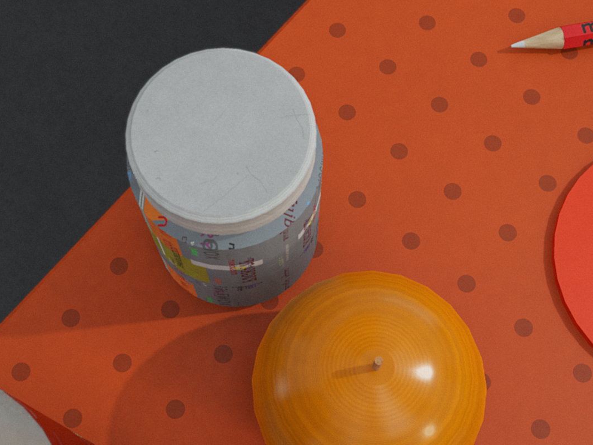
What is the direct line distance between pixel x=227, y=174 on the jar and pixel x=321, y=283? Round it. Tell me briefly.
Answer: The distance is about 6 cm.
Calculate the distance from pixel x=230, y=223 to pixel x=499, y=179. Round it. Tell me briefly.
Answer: It's about 15 cm.
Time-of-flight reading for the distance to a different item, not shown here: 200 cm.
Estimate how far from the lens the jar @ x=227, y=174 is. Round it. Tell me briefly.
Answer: About 30 cm.
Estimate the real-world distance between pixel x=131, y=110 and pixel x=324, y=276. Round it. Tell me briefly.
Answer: They're about 12 cm apart.
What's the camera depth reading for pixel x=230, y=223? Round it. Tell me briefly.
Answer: 30 cm, roughly.
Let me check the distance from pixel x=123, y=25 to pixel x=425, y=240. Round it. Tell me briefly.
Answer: It's about 107 cm.
